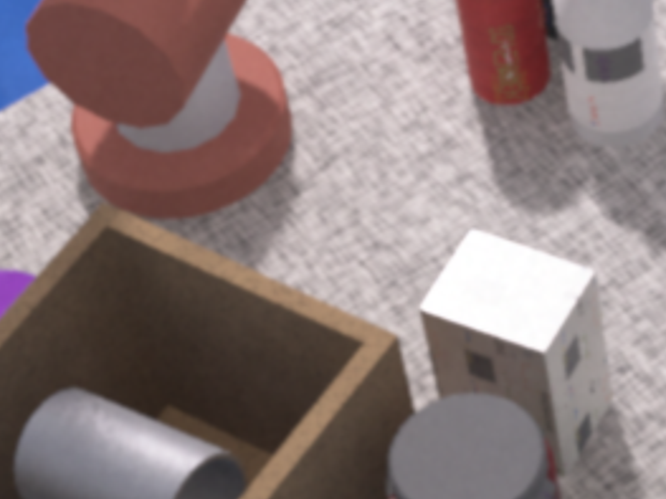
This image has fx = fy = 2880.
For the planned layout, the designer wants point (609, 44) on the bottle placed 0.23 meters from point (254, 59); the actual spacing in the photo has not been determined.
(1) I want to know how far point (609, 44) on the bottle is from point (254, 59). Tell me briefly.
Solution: roughly 0.25 meters
